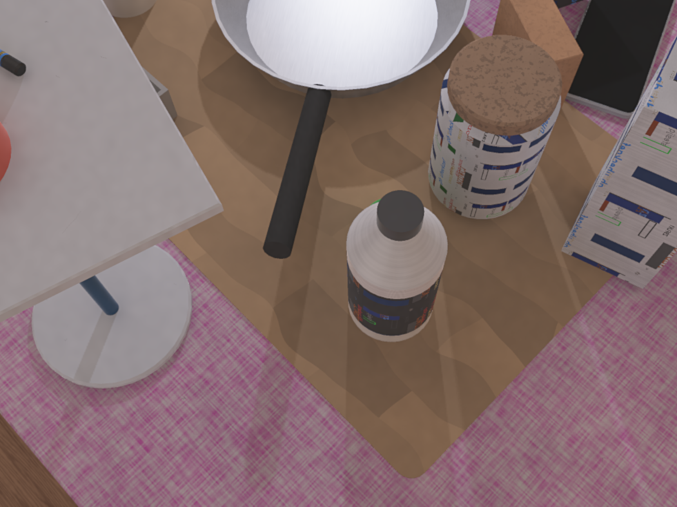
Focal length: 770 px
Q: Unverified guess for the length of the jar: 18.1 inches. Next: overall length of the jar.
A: 6 inches
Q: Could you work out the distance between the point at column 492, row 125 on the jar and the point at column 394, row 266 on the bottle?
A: 4.9 inches
